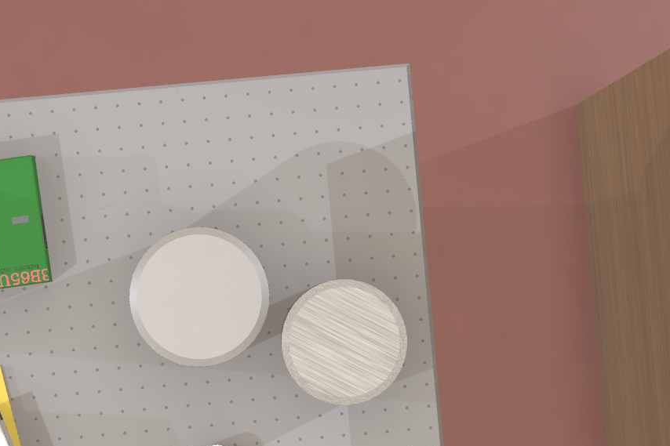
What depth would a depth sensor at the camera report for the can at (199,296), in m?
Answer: 1.83 metres
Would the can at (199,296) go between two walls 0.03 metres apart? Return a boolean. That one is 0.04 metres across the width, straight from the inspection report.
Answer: false
